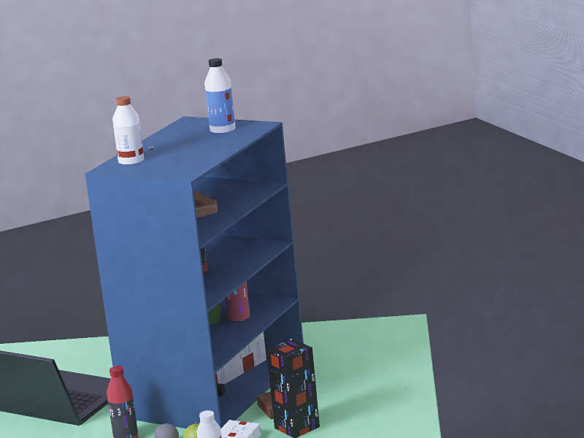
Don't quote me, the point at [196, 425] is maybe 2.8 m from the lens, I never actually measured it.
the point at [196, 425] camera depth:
3.41 m
